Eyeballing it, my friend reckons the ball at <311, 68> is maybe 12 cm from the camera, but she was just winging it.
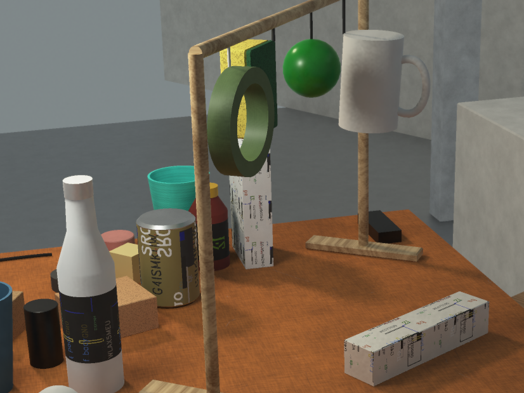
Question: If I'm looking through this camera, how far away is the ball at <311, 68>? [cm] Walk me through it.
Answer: Real size ≈ 6.5 cm
Edges: (283, 68), (340, 68)
Apparent size = 340 − 283 = 57 px
Focal length ≈ 1090 px
Distance = focal length × real size ÷ apparent size = 1090 × 6.5 ÷ 57 = 124.3 cm
